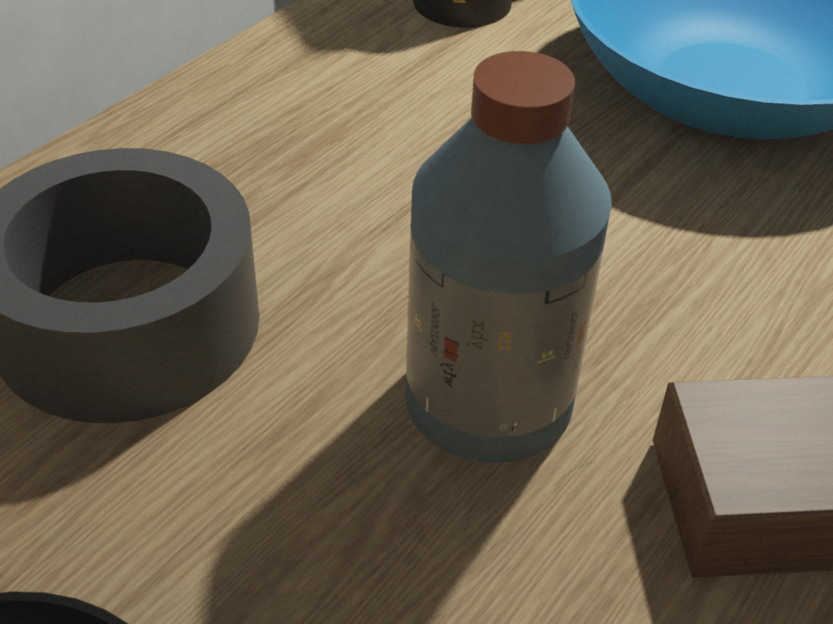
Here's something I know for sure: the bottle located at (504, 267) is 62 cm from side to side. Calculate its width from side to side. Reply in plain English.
Roughly 62 millimetres. The 62 cm figure must have the wrong number or unit.

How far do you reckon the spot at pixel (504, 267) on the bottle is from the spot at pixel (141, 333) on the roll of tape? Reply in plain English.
About 132 millimetres, straight-line.

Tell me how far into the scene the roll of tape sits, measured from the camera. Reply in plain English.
Around 393 millimetres.

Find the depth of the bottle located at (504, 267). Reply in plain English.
It's about 346 millimetres away.

